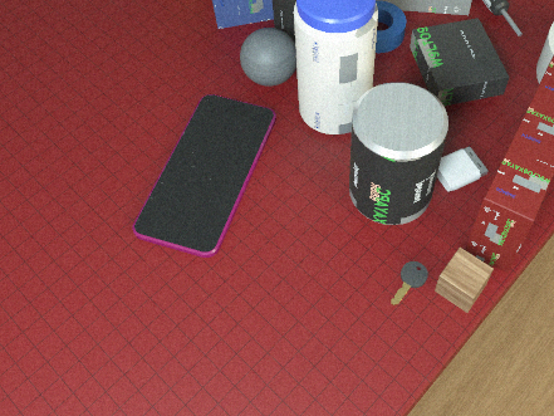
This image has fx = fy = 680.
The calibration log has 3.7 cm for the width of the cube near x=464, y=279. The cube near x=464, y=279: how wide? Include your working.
Actual size ≈ 3.7 cm (from the question)
No estimate is needed, so the answer is 3.7 cm.
